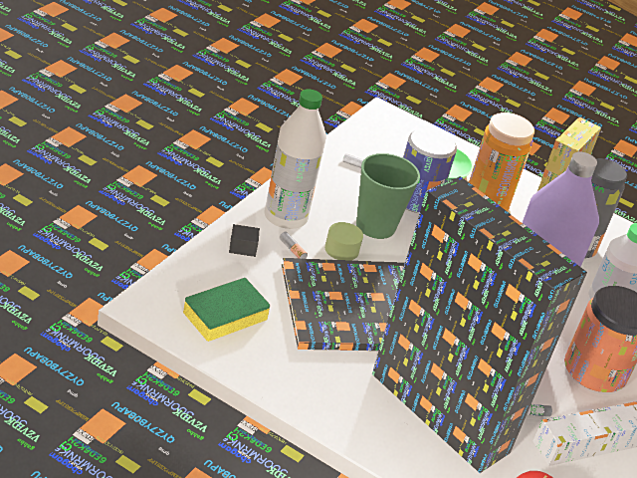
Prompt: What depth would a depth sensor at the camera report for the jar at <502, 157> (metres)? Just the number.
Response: 1.73

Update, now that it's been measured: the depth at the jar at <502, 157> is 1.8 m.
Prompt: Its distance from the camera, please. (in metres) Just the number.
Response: 1.8

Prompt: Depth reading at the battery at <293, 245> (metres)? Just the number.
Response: 1.71

